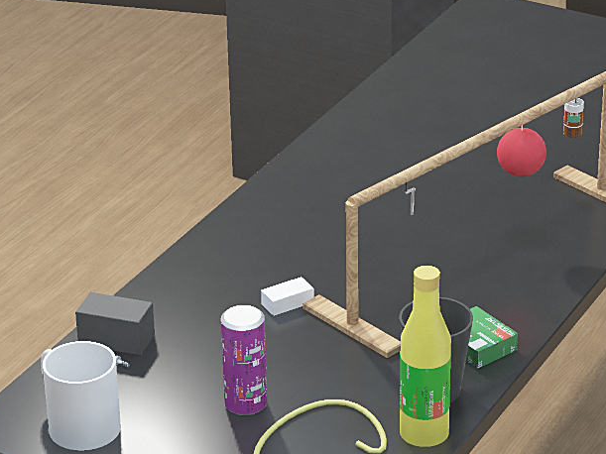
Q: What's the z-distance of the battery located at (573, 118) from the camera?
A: About 2.96 m
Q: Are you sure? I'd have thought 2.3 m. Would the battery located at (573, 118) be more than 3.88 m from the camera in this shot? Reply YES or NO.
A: NO
